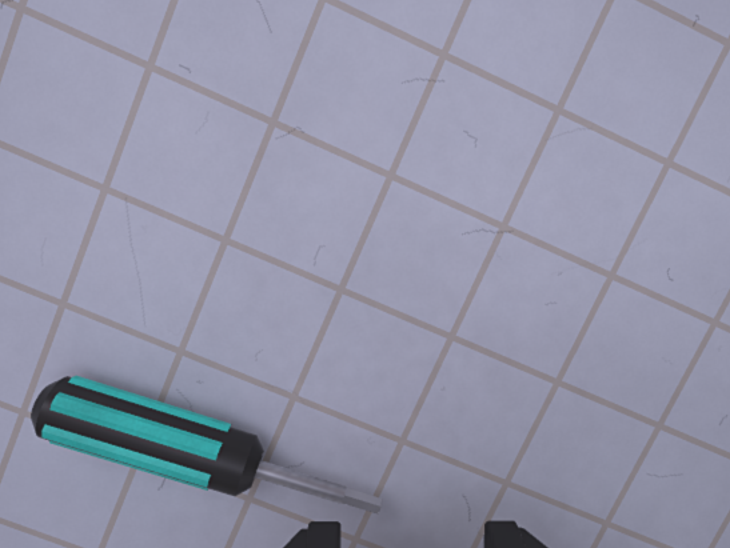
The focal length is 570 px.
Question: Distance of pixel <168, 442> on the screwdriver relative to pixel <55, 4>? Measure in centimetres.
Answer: Approximately 10.6 centimeters.

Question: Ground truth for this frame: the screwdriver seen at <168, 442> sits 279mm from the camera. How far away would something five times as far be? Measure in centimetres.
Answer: That comes to 139.5 centimeters.

